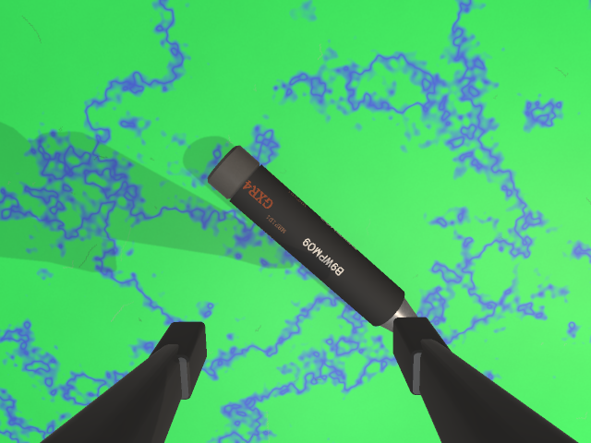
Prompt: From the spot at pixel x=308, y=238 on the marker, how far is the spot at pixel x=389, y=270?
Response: 0.038 m

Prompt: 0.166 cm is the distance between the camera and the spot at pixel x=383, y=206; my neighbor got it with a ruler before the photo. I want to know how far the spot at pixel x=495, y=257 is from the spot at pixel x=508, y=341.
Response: 0.034 m

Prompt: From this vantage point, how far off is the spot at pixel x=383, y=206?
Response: Roughly 0.166 m. The 0.166 cm figure must have the wrong number or unit.

